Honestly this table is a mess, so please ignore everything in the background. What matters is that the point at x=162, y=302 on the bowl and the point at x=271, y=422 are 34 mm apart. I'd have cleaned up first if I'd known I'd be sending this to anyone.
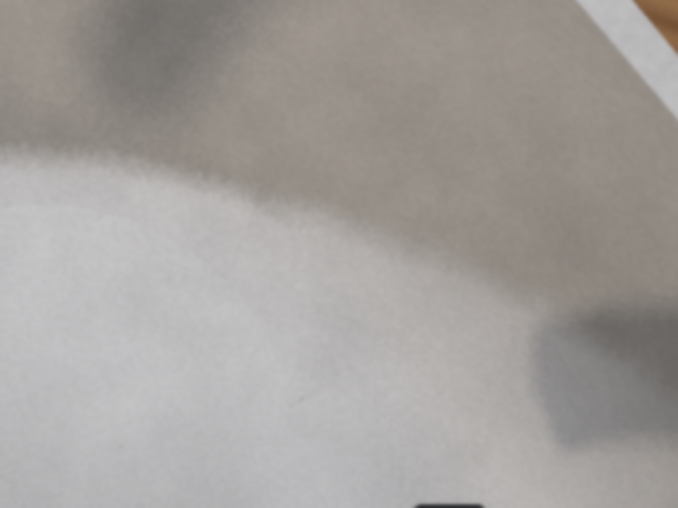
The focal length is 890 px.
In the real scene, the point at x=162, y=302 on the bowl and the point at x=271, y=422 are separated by 34 mm, point to point.
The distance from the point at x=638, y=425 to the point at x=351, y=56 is 72 mm.
